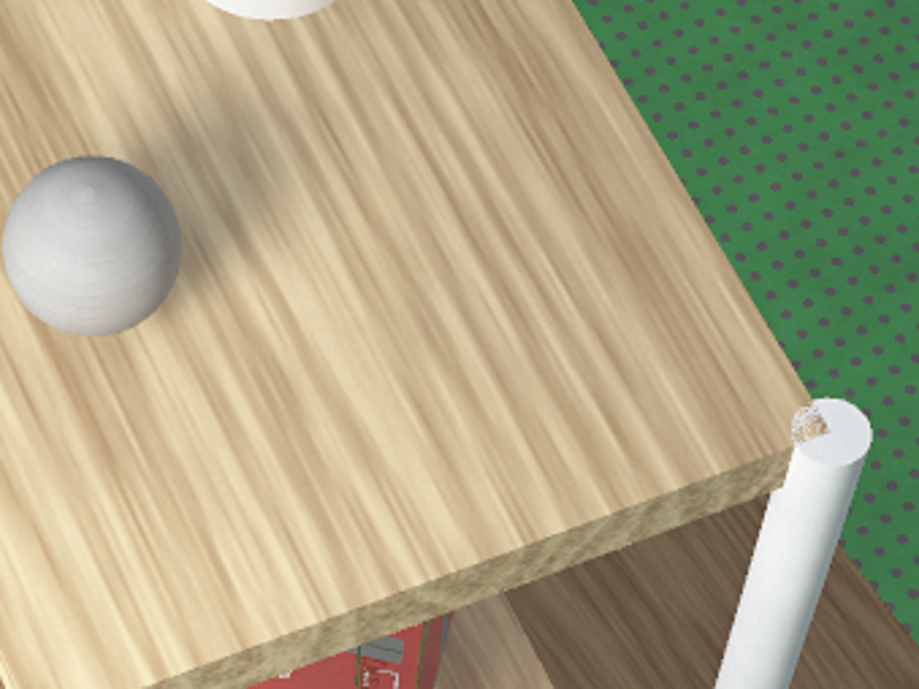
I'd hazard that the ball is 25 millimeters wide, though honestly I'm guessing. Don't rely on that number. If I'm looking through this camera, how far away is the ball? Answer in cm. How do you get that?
Actual size ≈ 3.8 cm
Edges: (4, 245), (180, 245)
Size in the image = 180 − 4 = 176 px
Focal length ≈ 3160 px
Distance = focal length × actual size ÷ size in the image = 3160 × 3.8 ÷ 176 = 68.2 cm
